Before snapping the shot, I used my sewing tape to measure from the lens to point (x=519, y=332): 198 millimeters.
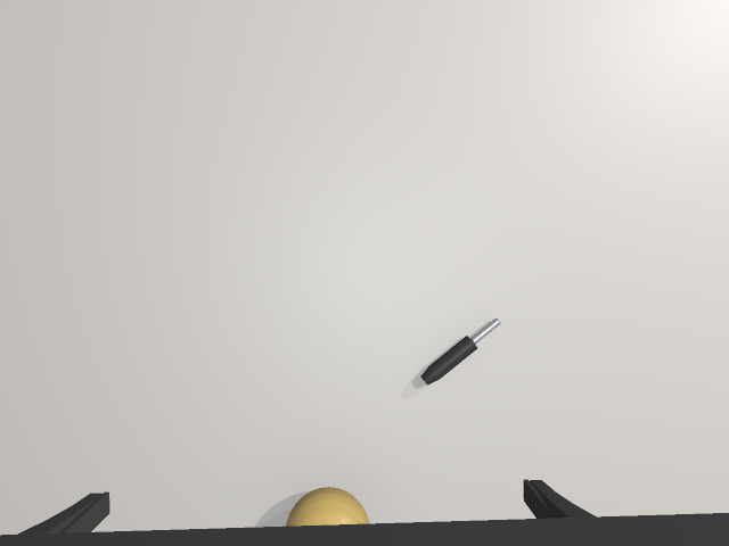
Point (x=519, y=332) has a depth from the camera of 198 millimeters.
